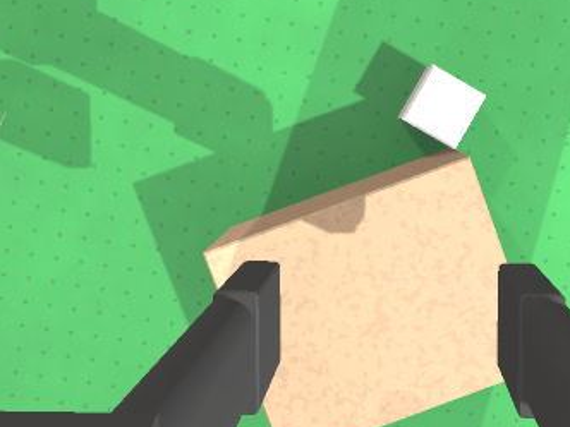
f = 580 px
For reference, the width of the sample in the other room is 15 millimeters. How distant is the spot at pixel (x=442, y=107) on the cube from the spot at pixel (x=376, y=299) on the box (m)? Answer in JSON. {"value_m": 0.071}
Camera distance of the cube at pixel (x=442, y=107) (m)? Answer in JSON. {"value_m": 0.2}
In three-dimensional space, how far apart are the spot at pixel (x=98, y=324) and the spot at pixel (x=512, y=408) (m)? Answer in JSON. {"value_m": 0.173}
